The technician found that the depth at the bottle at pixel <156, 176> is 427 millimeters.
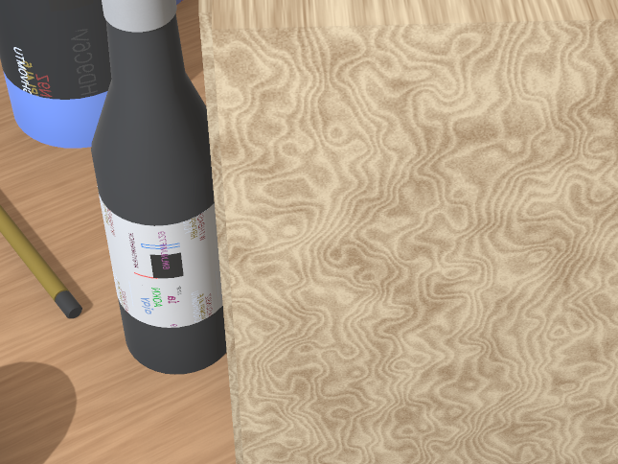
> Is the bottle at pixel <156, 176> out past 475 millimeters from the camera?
no
